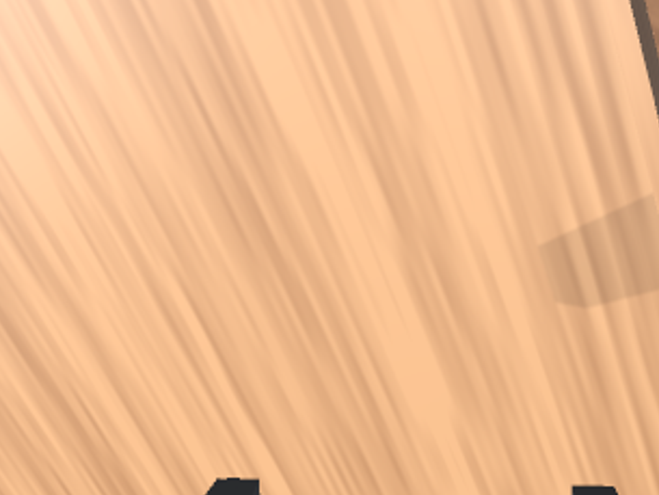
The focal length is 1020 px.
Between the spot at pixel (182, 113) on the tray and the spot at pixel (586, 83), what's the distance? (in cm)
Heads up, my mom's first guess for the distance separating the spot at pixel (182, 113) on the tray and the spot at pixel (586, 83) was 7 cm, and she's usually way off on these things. 5 cm.
